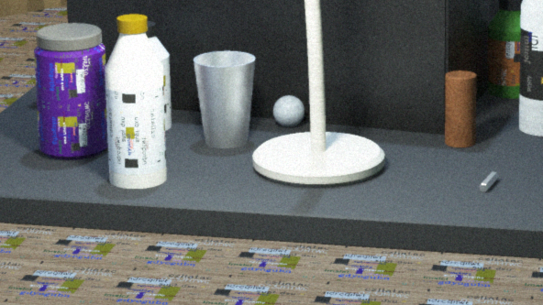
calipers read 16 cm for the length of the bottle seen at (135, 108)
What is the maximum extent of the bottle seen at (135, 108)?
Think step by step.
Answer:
Physical size = 16.0 cm (from the question)
So the length is 16.0 cm.
